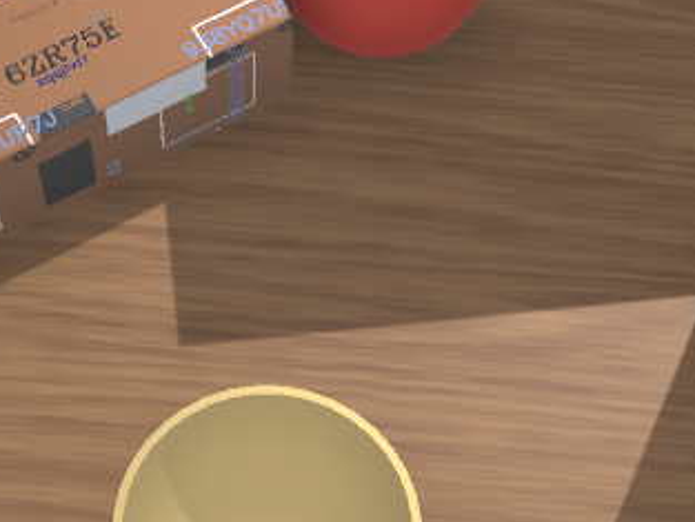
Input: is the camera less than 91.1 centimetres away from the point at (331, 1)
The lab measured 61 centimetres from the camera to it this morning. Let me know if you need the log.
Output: yes
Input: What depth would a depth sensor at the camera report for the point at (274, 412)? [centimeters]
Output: 57.2 centimetres from the camera.
